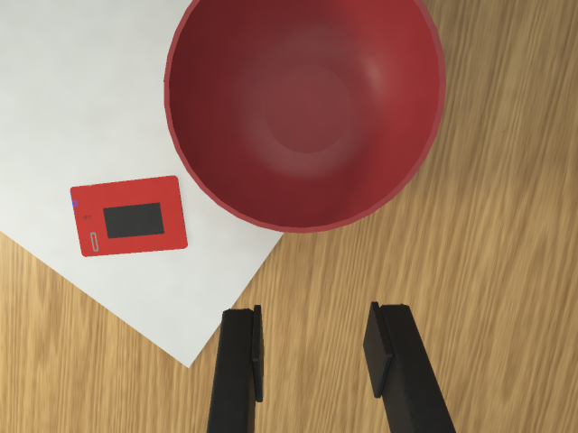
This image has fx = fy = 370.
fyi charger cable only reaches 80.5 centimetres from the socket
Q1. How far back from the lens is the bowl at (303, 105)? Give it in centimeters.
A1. 24.3 cm

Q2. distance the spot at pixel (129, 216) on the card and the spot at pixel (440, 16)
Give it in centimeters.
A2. 24.9 cm

